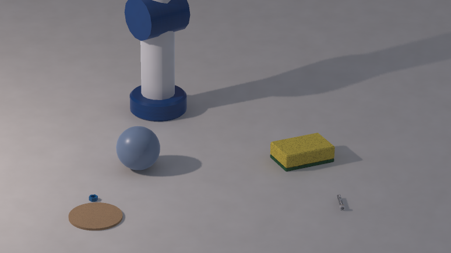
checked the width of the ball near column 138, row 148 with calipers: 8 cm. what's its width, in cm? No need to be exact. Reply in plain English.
8 cm wide.
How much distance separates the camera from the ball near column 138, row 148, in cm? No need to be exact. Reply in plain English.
That's 249 cm.
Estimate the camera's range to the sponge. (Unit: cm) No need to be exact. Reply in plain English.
It's 255 cm away.
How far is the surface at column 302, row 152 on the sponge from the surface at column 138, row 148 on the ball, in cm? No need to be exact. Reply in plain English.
Straight line: 31 cm.
